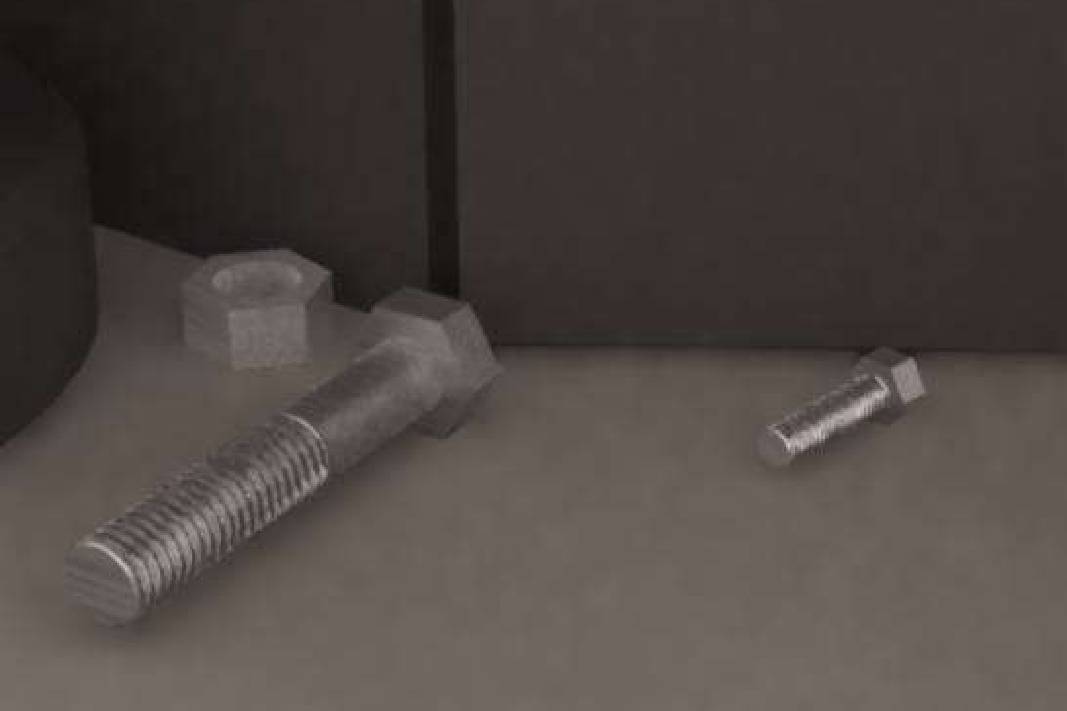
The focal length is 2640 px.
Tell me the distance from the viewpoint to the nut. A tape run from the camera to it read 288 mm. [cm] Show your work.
Distance from the camera ~ 28.8 cm, as given
There's nothing to calculate: the depth is 28.8 cm.
